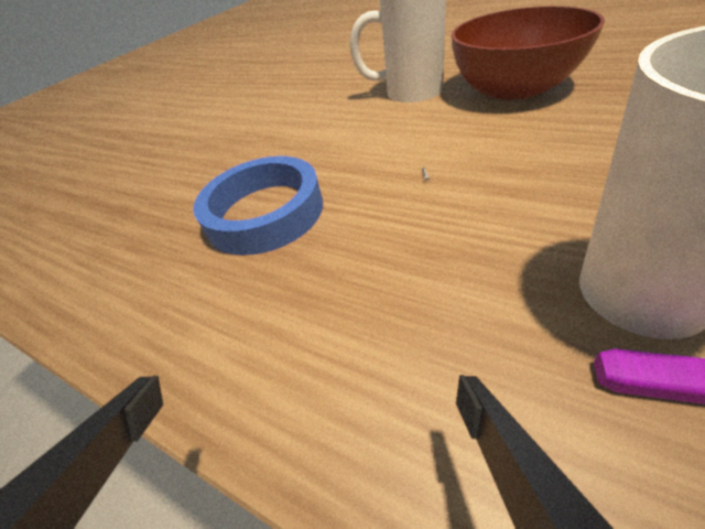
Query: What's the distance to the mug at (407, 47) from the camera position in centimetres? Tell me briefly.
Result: Relative to the camera, the mug at (407, 47) sits at a depth of 35.2 cm.
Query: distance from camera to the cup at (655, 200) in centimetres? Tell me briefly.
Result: Relative to the camera, the cup at (655, 200) sits at a depth of 12.2 cm.
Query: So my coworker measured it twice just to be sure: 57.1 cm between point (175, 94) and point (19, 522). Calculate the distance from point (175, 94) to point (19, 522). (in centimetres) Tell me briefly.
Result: The straight-line distance between point (175, 94) and point (19, 522) is 57.1 cm.
